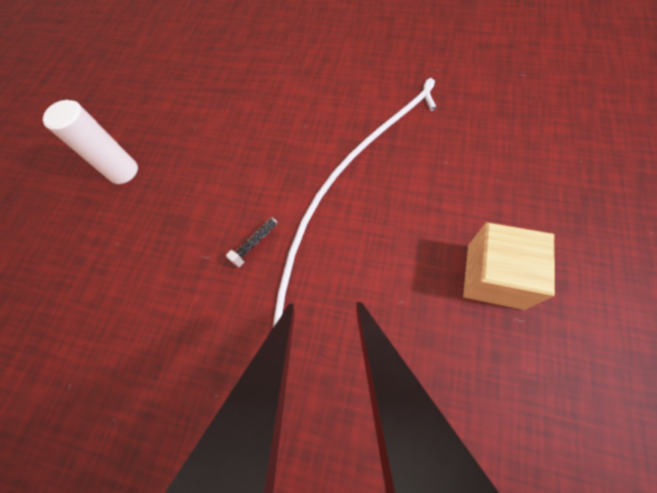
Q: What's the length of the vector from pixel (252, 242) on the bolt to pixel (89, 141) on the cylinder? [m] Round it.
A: 0.1 meters.
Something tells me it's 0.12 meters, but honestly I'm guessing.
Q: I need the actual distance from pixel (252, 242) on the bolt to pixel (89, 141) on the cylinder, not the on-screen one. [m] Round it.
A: 0.1 meters.
